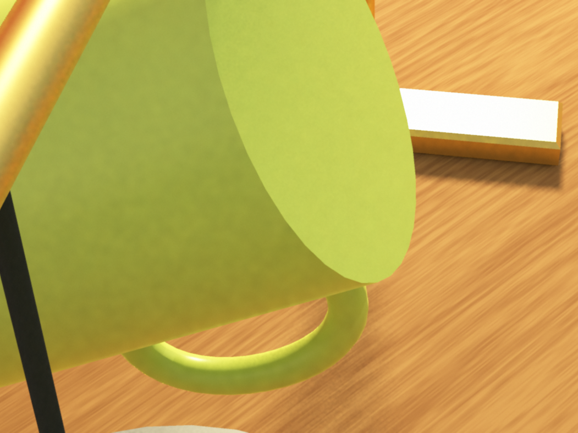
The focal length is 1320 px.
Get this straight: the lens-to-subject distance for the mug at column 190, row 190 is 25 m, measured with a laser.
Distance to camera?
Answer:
That 25 m doesn't fit this picture. I'd estimate 24.7 cm.
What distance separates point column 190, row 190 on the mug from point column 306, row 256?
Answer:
Approximately 2.6 cm
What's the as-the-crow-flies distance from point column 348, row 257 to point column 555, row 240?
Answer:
Approximately 23.5 cm
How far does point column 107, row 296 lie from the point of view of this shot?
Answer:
Approximately 26.9 cm
